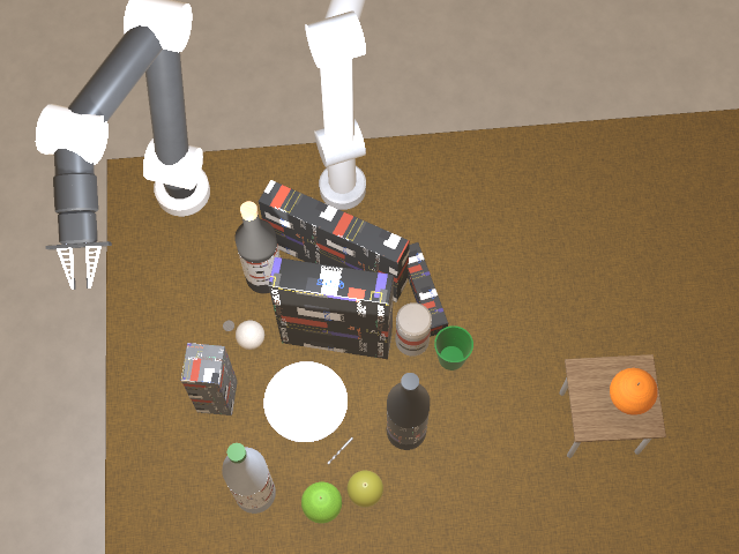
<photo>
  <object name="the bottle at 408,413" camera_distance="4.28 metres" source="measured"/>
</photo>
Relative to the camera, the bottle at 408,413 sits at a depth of 4.28 metres.
